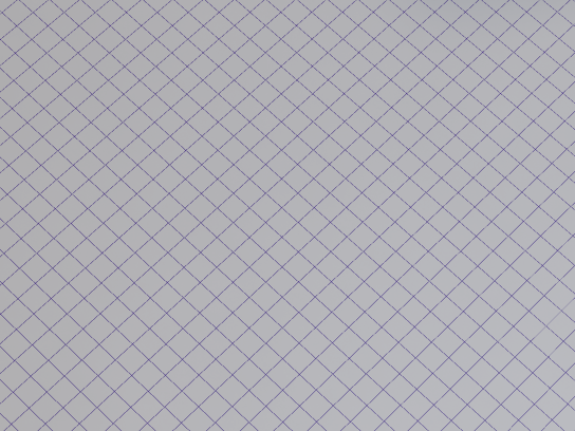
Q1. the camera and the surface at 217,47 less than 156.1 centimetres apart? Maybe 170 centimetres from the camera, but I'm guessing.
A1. Yes

